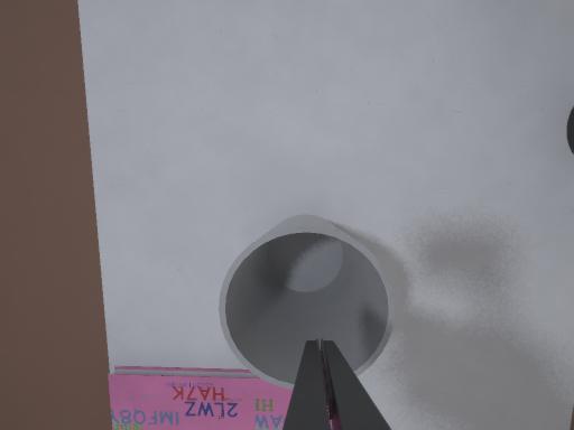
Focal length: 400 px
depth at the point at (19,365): 29.7 centimeters.
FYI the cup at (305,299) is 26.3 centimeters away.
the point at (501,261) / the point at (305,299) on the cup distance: 13.4 centimeters.
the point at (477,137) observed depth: 25.3 centimeters.
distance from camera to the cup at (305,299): 26.3 centimeters.
